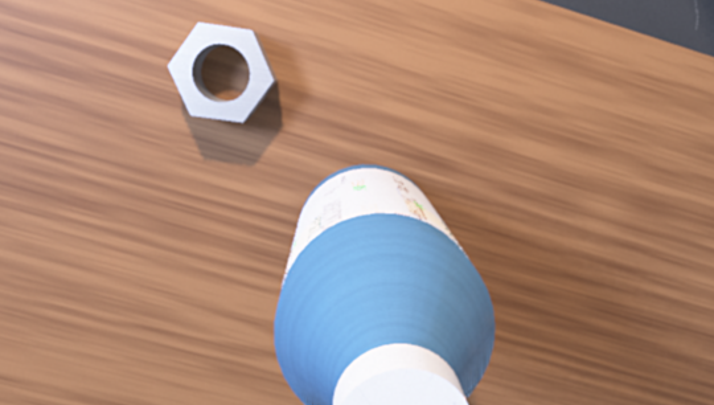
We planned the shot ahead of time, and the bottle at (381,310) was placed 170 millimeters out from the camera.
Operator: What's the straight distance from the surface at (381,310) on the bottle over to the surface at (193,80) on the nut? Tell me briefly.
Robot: 167 millimeters
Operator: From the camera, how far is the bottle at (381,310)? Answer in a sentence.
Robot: The stated value is 170 millimeters.
